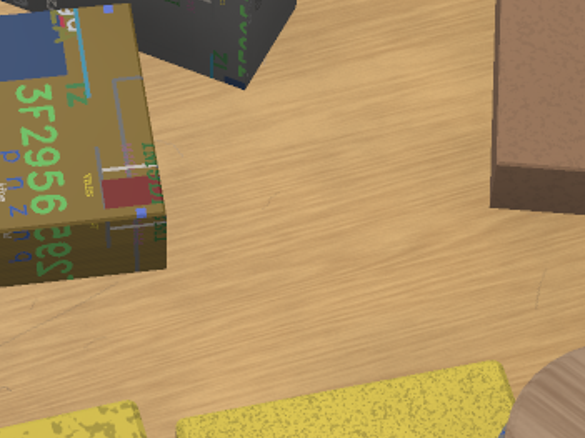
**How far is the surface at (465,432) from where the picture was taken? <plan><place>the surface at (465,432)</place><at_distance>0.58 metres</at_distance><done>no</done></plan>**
Roughly 0.696 metres.

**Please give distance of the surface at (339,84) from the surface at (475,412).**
Roughly 0.149 metres.

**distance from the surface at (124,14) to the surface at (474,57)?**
Roughly 0.116 metres.

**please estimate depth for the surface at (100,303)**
Roughly 0.75 metres.

